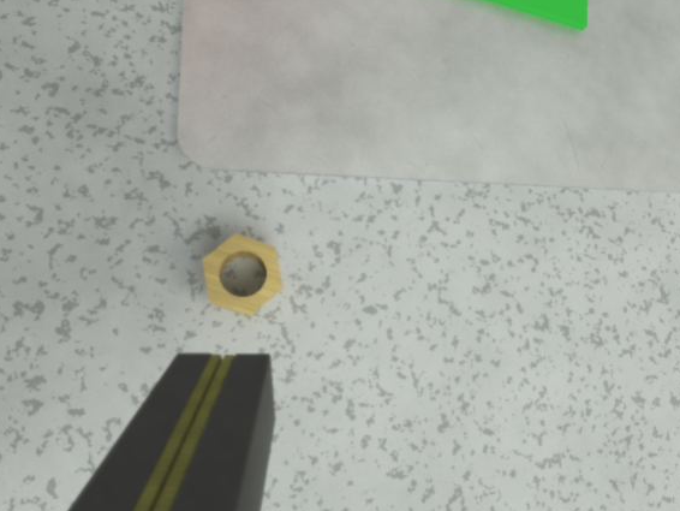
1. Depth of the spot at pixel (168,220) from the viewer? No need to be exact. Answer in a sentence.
The distance from the camera to the spot at pixel (168,220) is 16 centimeters.
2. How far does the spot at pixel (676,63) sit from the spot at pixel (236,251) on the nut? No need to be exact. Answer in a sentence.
Taking depth into account, the spot at pixel (236,251) on the nut and the spot at pixel (676,63) are 25 centimeters apart.
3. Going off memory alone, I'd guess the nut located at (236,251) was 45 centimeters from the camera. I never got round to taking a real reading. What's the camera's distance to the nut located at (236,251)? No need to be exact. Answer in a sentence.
The camera is separated from the nut located at (236,251) by 15 centimeters.
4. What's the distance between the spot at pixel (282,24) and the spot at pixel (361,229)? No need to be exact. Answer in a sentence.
In the real scene, the spot at pixel (282,24) and the spot at pixel (361,229) are separated by 9 centimeters, point to point.
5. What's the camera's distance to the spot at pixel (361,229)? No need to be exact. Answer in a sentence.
The distance from the camera to the spot at pixel (361,229) is 18 centimeters.
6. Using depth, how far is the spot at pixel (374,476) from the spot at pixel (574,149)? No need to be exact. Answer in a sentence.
Taking depth into account, the spot at pixel (374,476) and the spot at pixel (574,149) are 17 centimeters apart.
